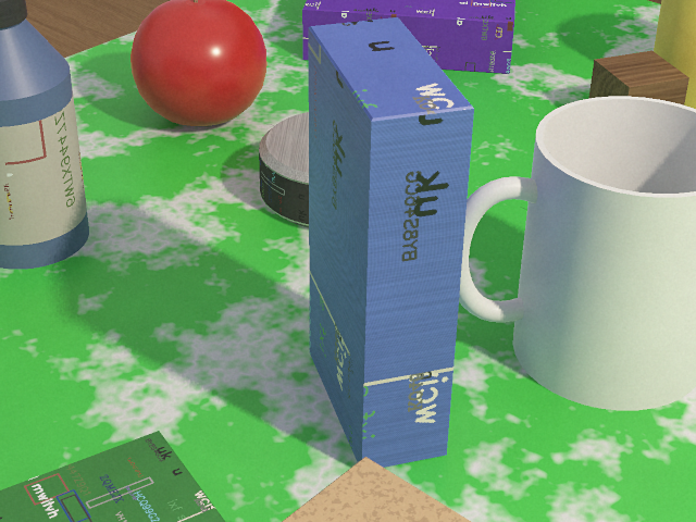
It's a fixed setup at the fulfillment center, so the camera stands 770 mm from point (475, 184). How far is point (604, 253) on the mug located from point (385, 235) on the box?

~117 mm.

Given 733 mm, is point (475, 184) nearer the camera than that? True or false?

False.

